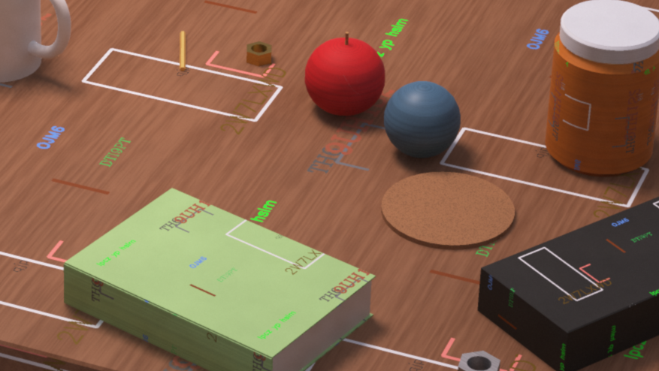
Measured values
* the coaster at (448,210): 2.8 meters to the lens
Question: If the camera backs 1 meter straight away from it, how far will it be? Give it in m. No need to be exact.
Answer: It works out to 3.8 meters.

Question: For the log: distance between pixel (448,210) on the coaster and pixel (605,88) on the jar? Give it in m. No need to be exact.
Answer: It comes to 0.2 meters.

